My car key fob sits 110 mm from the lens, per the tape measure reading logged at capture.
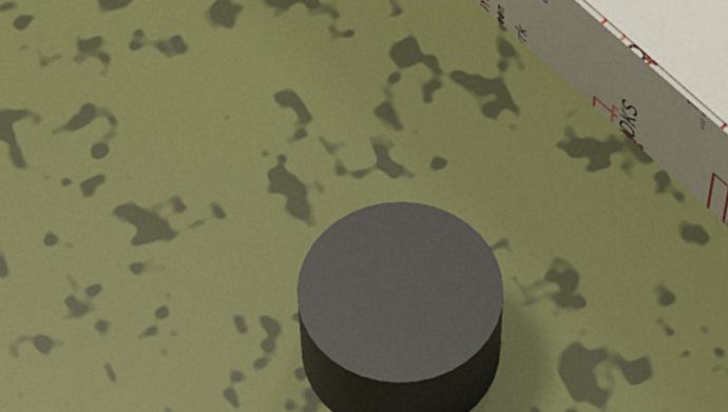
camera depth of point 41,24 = 595 mm
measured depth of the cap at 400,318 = 532 mm
